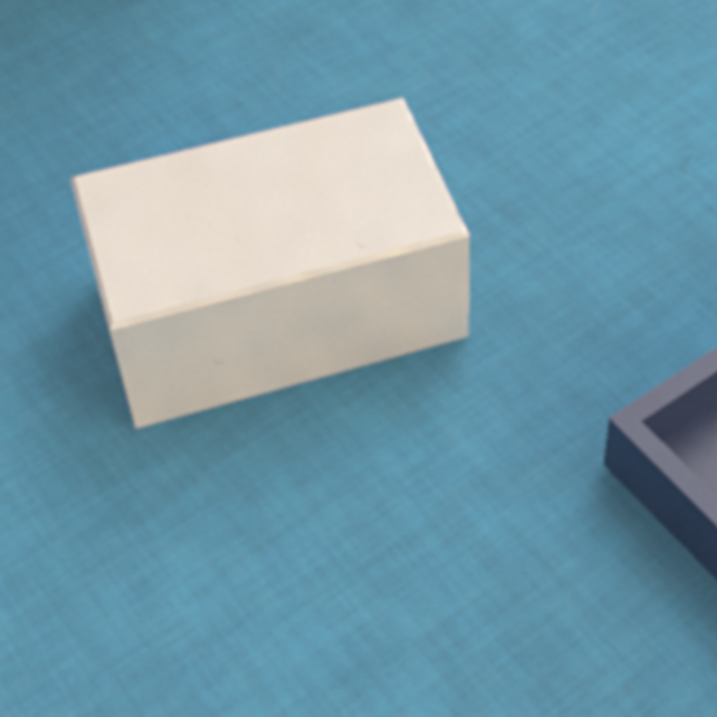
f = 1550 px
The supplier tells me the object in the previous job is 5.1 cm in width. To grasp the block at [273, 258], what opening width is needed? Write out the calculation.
Depth ≈ 25.8 cm
Opposite edges: (103, 303), (456, 210)
Span in pixels = √((456 − 103)² + (303 − 210)²) = 365 px
Actual span = depth × span in pixels / focal length = 25.8 × 365 / 1550 = 6.1 cm
